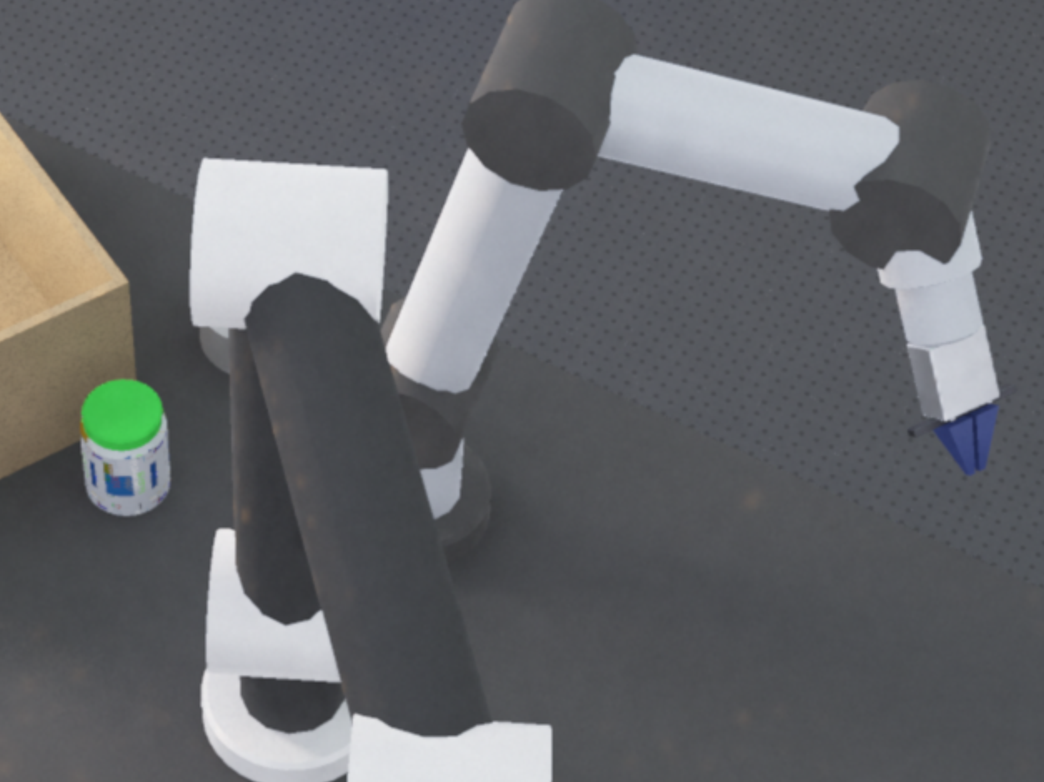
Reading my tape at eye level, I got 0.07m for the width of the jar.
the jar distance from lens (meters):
2.34
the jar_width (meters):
0.07
